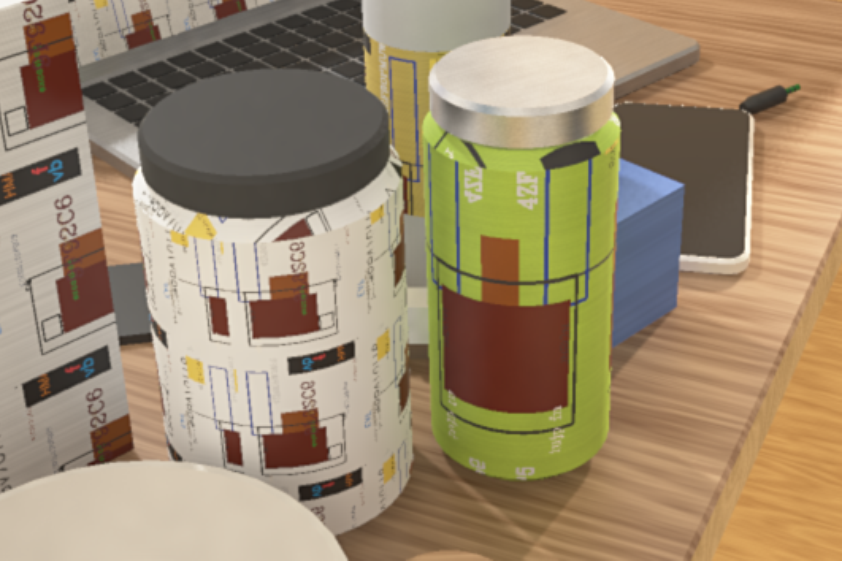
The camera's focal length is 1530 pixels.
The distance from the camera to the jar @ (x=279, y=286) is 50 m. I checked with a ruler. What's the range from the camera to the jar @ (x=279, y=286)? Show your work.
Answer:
50 m can't be right, so I'll go by the picture.
Physical size: about 8.4 cm
Opposite edges: (149, 307), (407, 297)
Size in the image = sqrt((407 - 149)^2 + (307 - 297)^2) = 258 px
Distance = focal length * physical size / size in the image = 1530 * 8.4 / 258 = 49.8 cm
